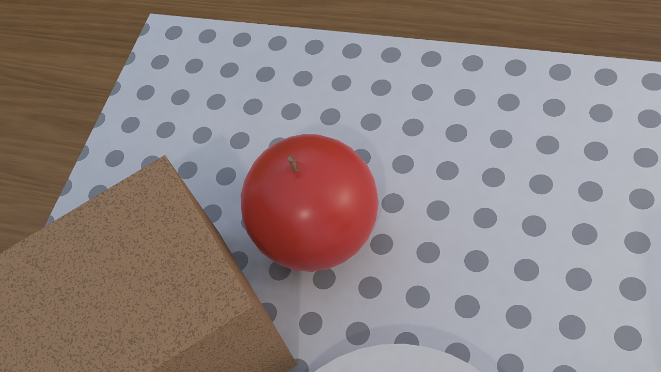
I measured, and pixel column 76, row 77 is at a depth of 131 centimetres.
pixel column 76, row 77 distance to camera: 131 centimetres
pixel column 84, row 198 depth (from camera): 35 centimetres
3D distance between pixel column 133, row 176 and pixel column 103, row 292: 4 centimetres
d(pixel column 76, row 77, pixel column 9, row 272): 113 centimetres
